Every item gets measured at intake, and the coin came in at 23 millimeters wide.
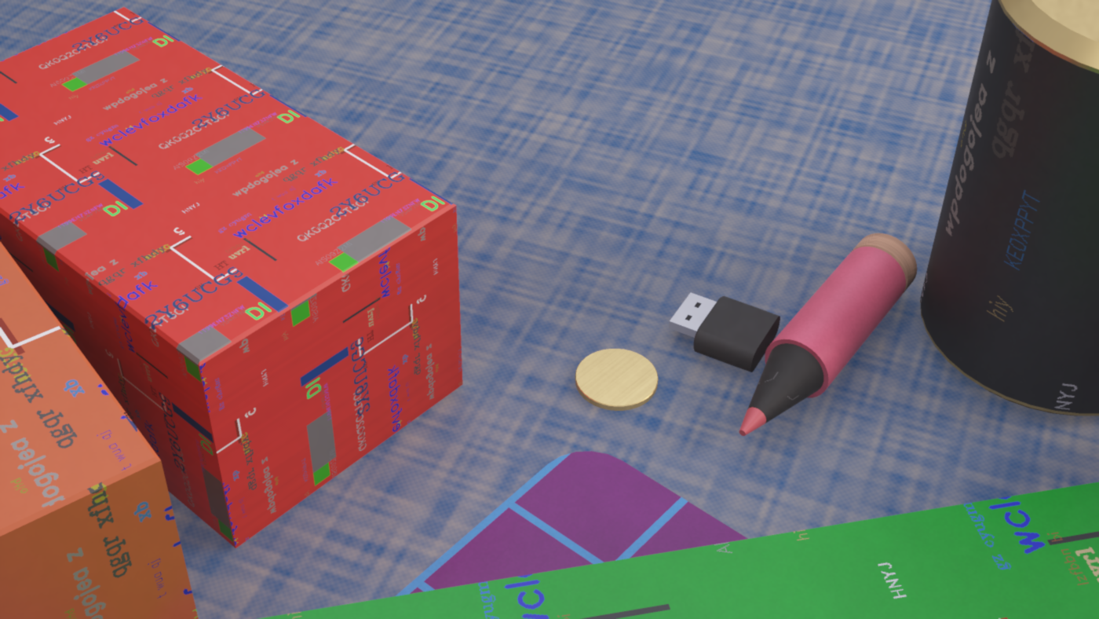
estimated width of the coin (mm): 23
